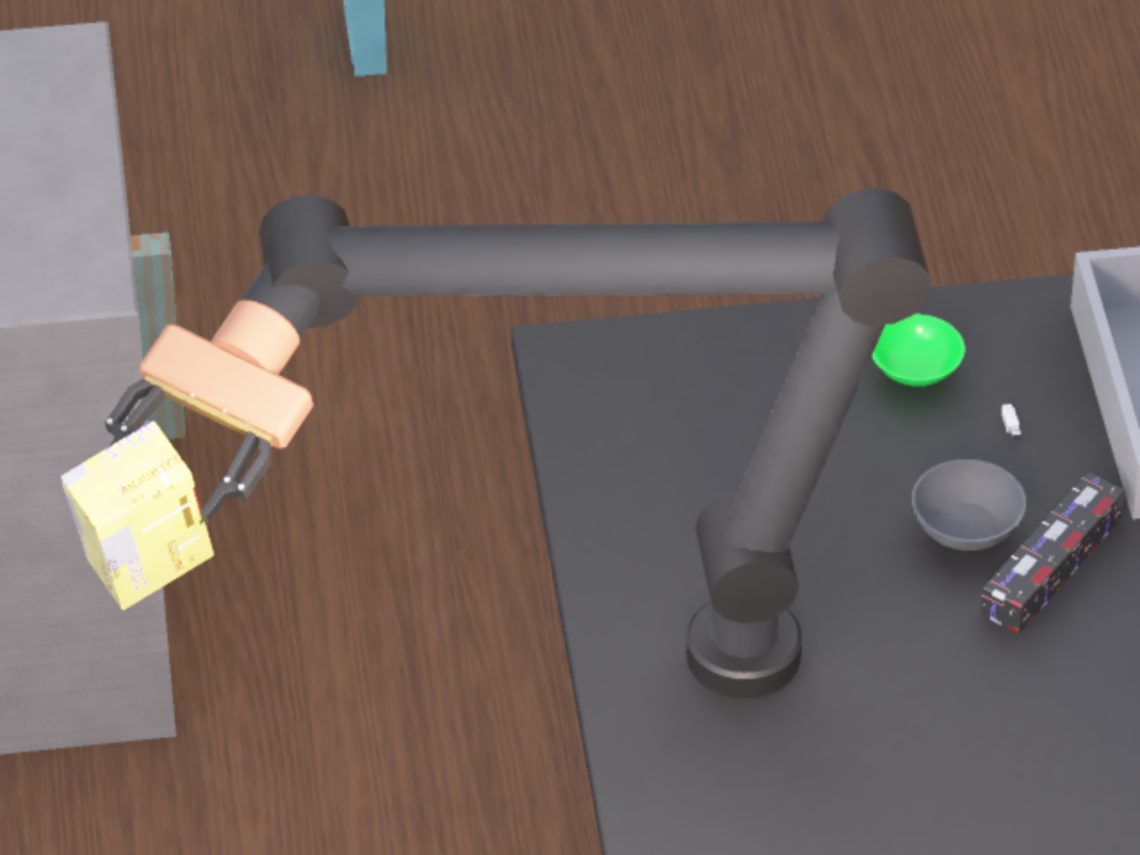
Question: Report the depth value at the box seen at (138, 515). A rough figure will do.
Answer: About 439 cm from the camera.

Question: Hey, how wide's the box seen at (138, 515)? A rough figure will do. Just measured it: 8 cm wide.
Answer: 8 cm

